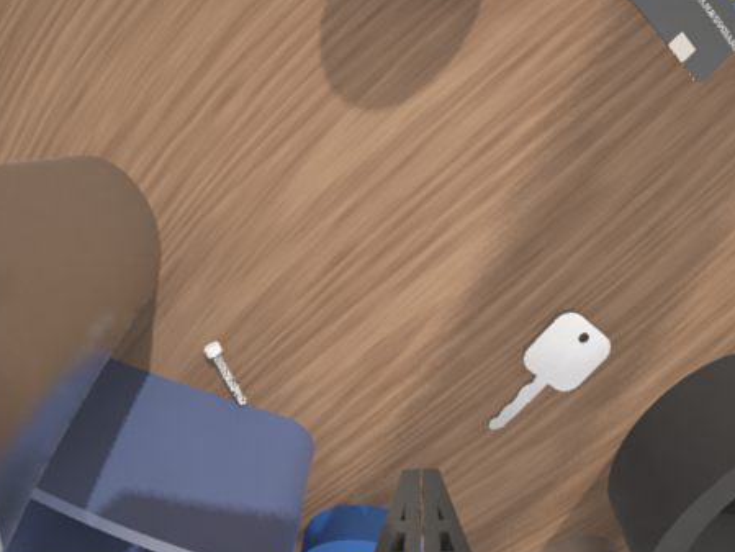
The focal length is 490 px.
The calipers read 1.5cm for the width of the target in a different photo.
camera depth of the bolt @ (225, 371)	16.3cm
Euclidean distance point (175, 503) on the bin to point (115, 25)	14.2cm
